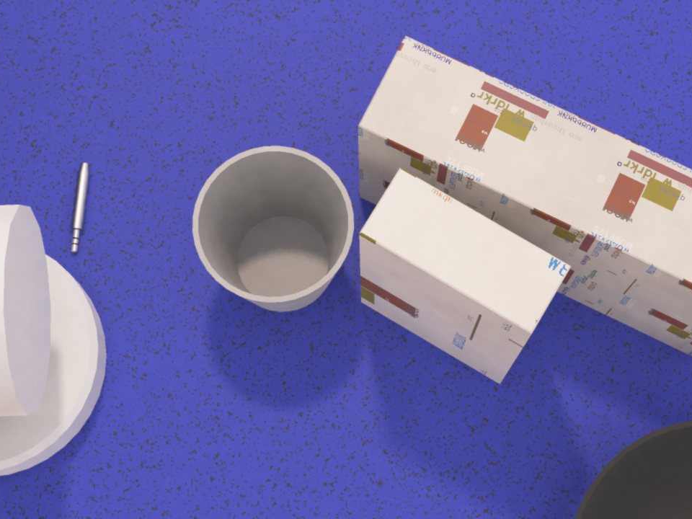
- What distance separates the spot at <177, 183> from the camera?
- 90.2 cm
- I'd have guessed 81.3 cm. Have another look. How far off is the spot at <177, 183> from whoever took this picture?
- 90.2 cm
